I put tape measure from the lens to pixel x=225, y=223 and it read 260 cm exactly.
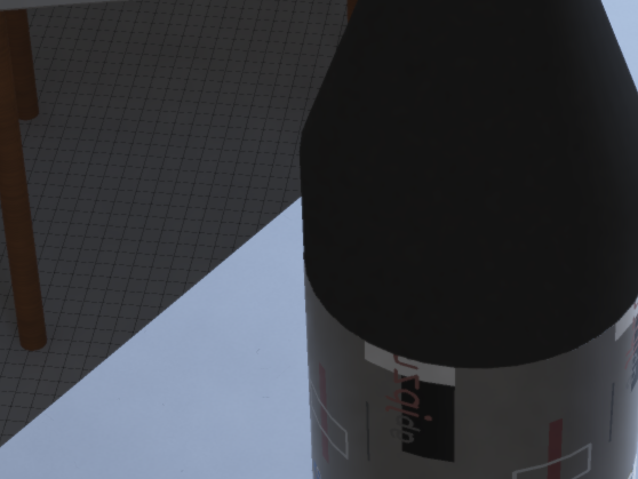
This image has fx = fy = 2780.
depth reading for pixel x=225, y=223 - 260 cm
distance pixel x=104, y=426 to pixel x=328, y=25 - 231 cm
